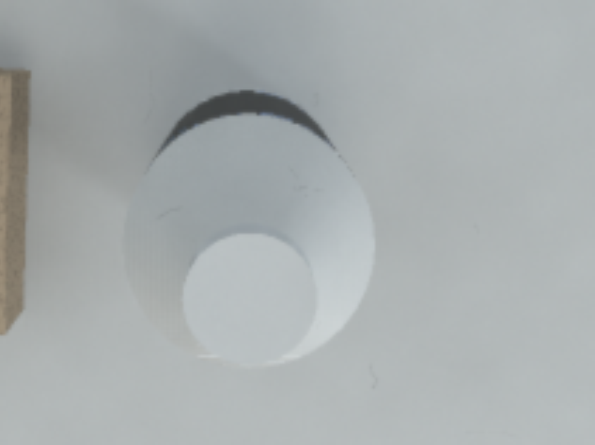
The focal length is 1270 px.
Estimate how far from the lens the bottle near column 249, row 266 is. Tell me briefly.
The camera is 28.1 cm from the bottle near column 249, row 266.
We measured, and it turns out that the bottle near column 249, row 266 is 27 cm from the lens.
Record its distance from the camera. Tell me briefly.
The depth is 27 cm.
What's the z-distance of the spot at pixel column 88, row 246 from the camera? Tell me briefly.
47.9 cm.
